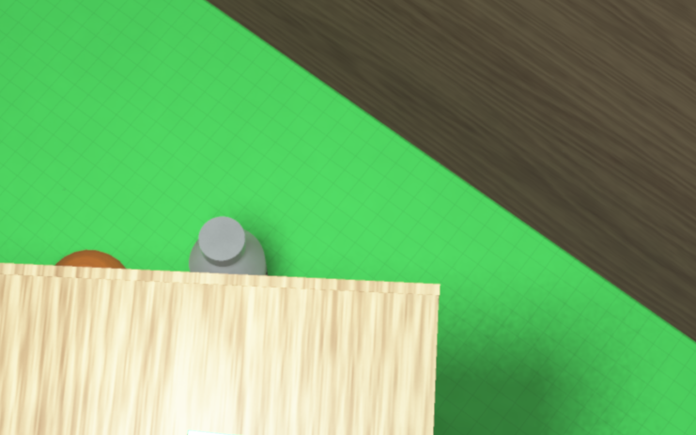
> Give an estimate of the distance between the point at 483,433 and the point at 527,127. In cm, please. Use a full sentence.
Going straight from the point at 483,433 to the point at 527,127 covers 92.7 centimetres.
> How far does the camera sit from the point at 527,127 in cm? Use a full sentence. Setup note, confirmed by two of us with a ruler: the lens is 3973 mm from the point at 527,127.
The camera is separated from the point at 527,127 by 397.3 centimetres.
